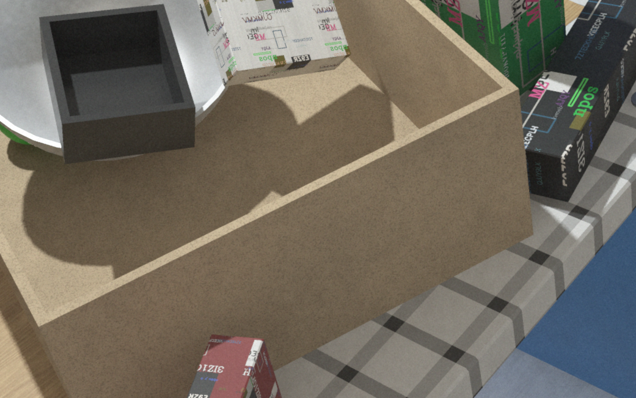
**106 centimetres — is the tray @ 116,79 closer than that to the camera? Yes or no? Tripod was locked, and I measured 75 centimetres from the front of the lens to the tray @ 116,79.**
Yes.

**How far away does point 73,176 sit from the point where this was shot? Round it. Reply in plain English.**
80 centimetres from the camera.

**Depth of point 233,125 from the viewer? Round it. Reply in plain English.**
That's 81 centimetres.

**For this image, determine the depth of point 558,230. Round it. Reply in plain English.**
71 centimetres.

